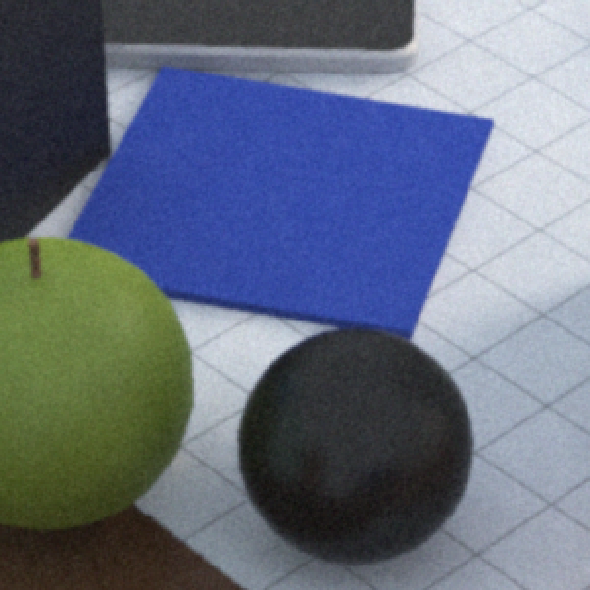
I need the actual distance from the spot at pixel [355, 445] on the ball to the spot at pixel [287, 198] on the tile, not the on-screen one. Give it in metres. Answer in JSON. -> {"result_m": 0.161}
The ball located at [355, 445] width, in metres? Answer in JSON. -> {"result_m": 0.055}
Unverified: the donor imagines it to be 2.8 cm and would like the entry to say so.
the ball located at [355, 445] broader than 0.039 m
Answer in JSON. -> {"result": true}
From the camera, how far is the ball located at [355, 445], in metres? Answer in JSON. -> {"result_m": 0.646}
